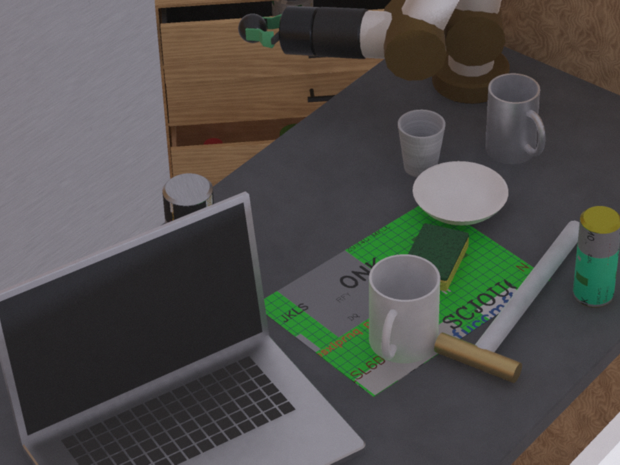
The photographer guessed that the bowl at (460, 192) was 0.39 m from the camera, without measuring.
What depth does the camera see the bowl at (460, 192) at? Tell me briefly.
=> The depth is 2.61 m.
